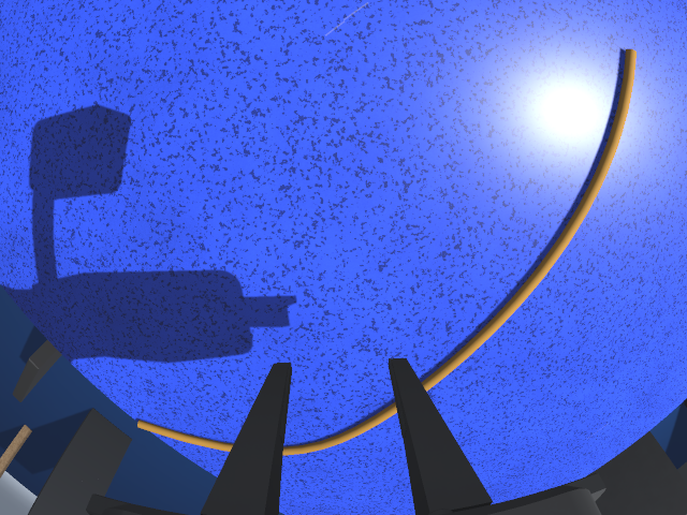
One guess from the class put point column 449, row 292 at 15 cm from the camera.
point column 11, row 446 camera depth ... 140.6 cm
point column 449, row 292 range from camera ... 17.4 cm
